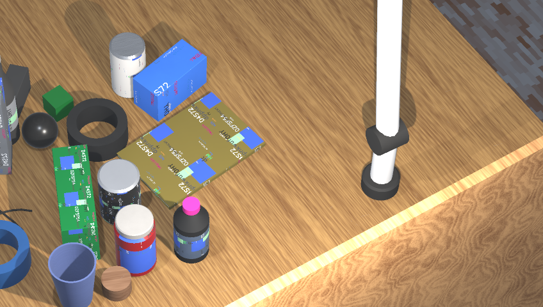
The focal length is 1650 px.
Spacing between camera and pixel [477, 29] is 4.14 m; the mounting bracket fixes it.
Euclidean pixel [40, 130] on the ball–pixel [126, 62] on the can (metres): 0.2
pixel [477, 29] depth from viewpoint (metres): 4.14
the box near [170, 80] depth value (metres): 3.04
